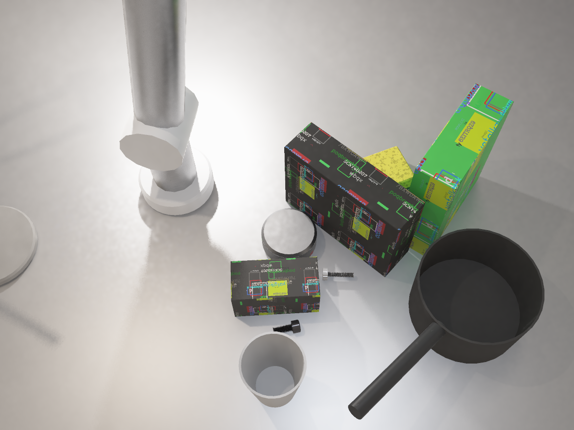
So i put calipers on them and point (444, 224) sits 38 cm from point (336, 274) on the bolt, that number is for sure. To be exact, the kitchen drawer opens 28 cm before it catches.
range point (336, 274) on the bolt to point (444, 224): 38 cm.
